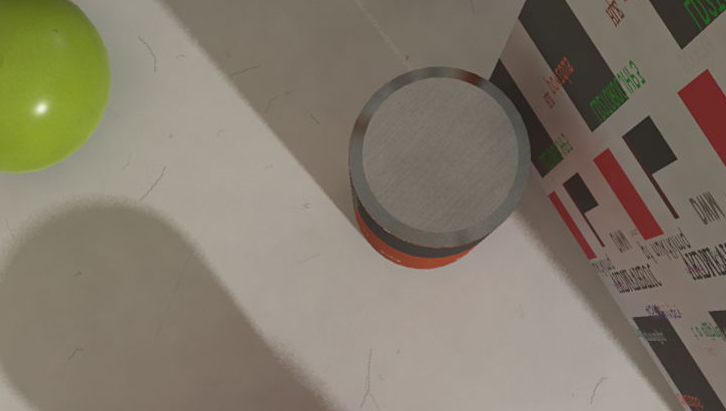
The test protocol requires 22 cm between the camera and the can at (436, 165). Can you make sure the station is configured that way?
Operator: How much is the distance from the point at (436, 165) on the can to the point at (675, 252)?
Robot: Estimated: 7.2 cm.
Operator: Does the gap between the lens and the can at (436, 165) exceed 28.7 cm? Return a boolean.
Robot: True
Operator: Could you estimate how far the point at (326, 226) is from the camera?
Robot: 52.7 cm.
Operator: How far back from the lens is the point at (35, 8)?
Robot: The depth is 47.8 cm.
